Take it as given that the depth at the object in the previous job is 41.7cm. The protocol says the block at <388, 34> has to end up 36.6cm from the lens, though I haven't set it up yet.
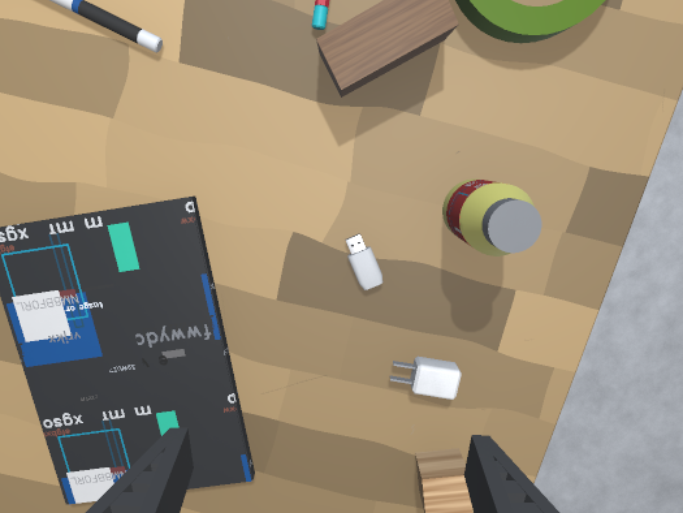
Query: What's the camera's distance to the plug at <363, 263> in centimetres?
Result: About 37.9cm
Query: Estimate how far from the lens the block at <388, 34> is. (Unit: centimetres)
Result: About 31.7cm
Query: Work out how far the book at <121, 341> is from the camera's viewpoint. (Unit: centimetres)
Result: About 38.9cm
